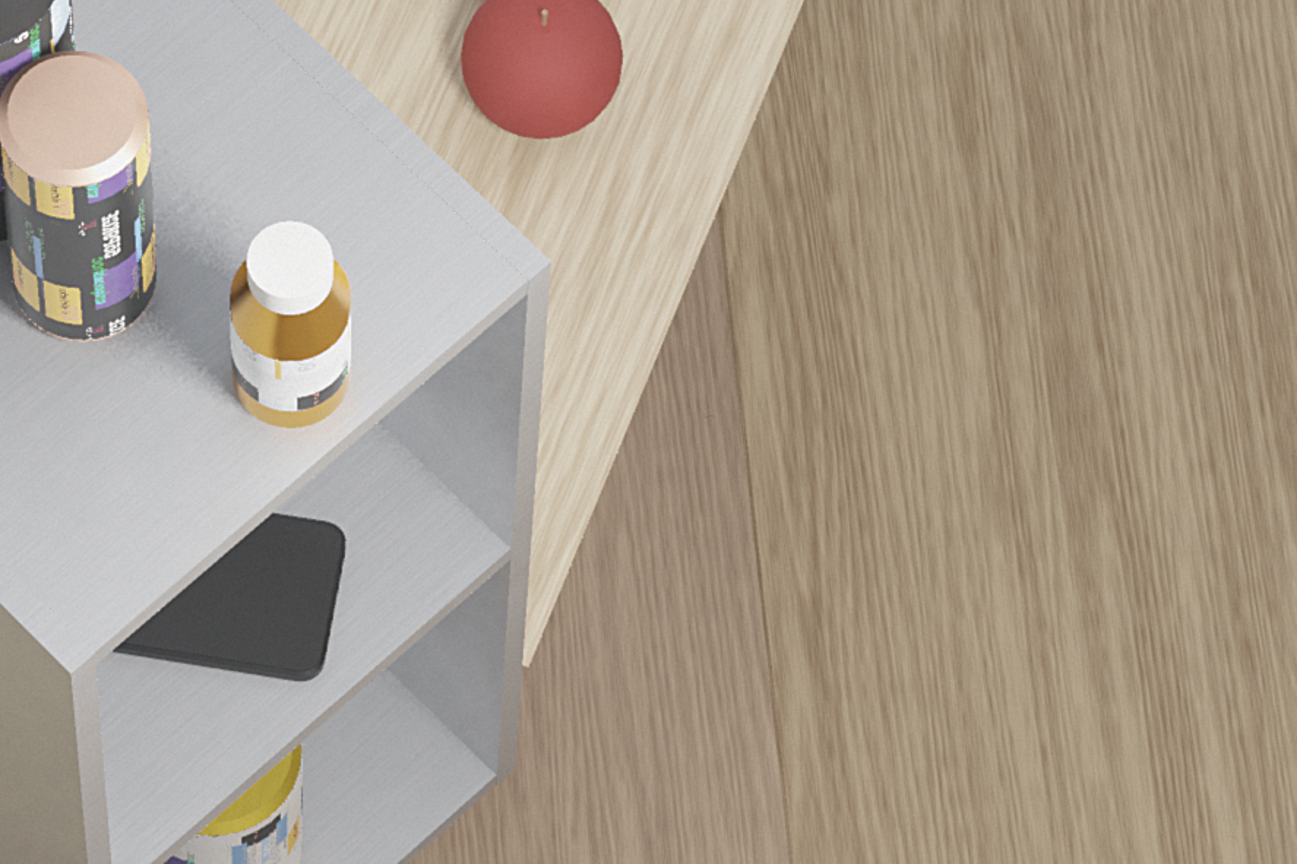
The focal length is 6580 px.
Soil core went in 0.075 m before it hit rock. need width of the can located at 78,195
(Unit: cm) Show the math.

Depth ≈ 231.6 cm
Edge pixels: (5, 200), (151, 191)
Apparent span = √((151 - 5)² + (200 - 191)²) = 146 px
Real span = depth · apparent span / focal length = 231.6 · 146 / 6580 = 5.1 cm
